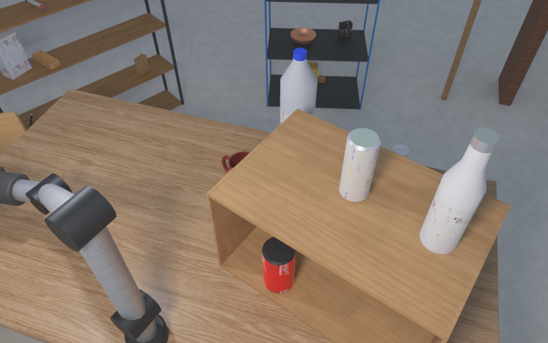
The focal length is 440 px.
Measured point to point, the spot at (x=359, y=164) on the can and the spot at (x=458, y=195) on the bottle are 16 centimeters apart.
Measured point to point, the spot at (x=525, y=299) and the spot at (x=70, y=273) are 162.3 centimeters apart.
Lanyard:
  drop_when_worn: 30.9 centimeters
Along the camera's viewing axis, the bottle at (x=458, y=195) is 61.2 centimeters out.
